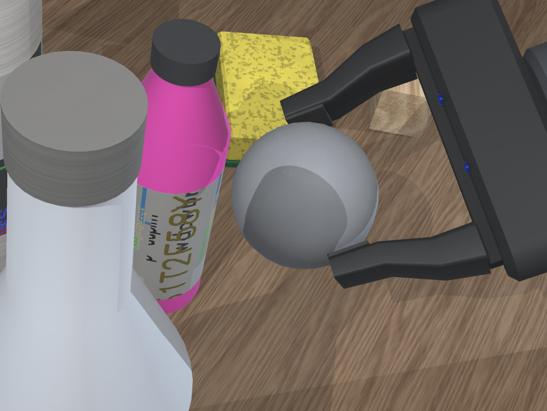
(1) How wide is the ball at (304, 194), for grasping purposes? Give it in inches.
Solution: 2.5 inches, roughly.
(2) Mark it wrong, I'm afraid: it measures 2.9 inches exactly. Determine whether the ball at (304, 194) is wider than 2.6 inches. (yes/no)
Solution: Yes.
